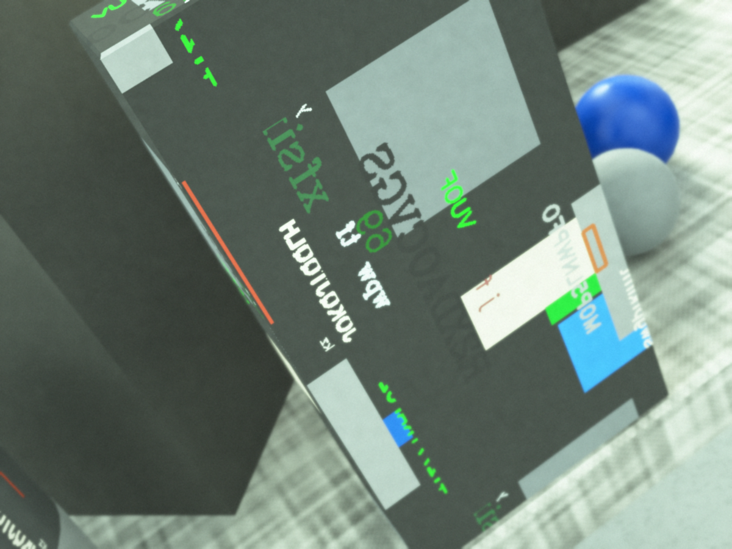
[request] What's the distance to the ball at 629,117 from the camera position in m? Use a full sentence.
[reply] The camera sees the ball at 629,117 at a depth of 0.374 m.
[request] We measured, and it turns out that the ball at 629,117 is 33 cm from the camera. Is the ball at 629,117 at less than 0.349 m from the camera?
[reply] Yes
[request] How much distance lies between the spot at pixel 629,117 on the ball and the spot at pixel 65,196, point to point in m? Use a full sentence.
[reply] The distance from the spot at pixel 629,117 on the ball to the spot at pixel 65,196 is 0.187 m.
